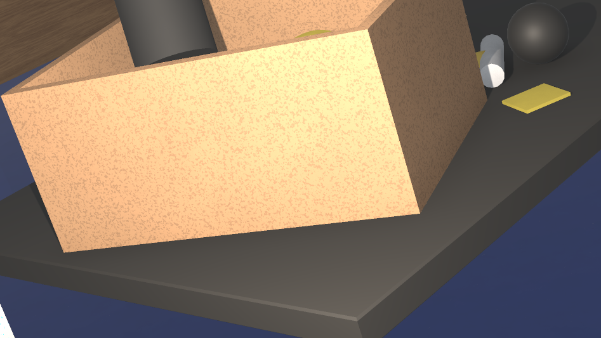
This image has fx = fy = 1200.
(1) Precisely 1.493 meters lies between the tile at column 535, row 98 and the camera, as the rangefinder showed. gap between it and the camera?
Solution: The distance between the lens and the tile at column 535, row 98 is 1.493 meters.
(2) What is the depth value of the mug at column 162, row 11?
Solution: Along the camera's viewing axis, the mug at column 162, row 11 is 1.483 meters out.
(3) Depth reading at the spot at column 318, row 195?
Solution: Seen from the camera, the spot at column 318, row 195 lies at a depth of 1.322 meters.
